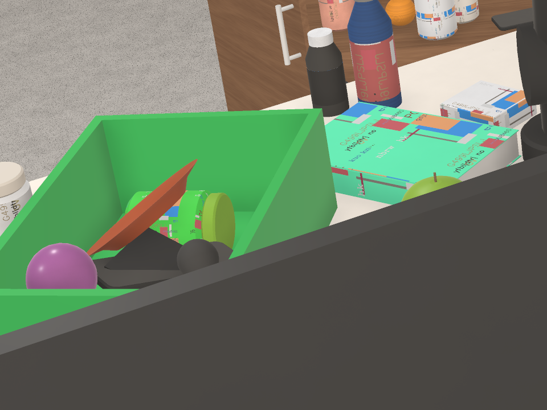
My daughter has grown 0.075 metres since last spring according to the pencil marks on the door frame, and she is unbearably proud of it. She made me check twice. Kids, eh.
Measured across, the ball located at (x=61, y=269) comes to 0.06 metres.
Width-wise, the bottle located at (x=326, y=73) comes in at 0.04 metres.
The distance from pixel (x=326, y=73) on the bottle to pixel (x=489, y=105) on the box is 0.21 metres.
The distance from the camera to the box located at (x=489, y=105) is 1.96 metres.
